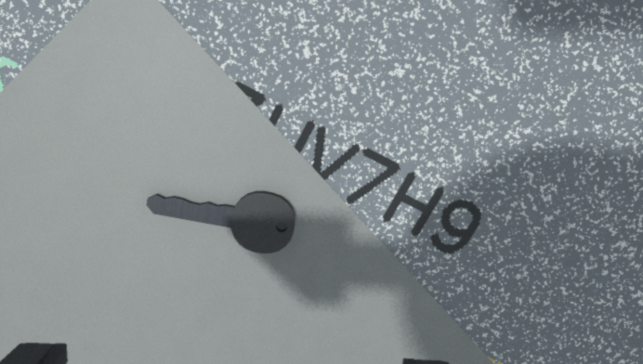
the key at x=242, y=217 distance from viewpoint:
232 millimetres
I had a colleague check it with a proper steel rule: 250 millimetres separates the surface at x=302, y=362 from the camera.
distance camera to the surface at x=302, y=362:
250 millimetres
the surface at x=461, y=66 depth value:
219 millimetres
